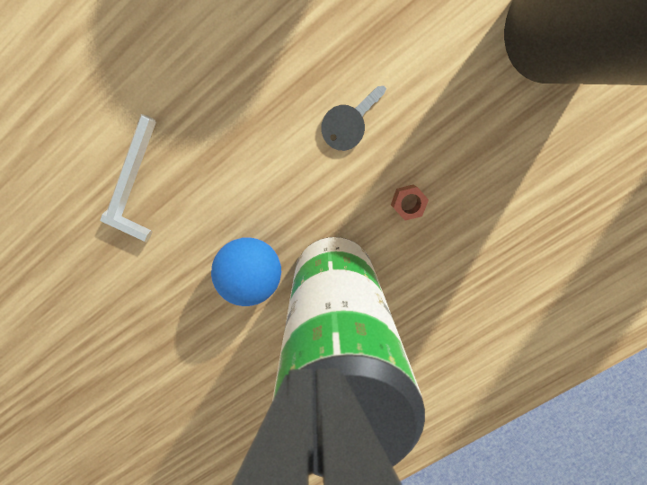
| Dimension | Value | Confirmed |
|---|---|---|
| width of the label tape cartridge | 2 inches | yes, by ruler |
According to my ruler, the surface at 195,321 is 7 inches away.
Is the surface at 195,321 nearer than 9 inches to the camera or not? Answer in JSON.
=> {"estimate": true}
